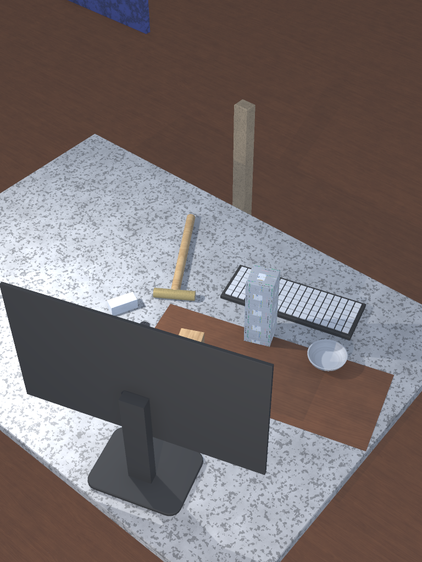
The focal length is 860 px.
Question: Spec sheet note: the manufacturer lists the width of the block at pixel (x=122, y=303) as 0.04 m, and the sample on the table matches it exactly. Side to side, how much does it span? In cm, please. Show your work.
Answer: True size = 4.0 cm, as given
Answer: 4.0 cm
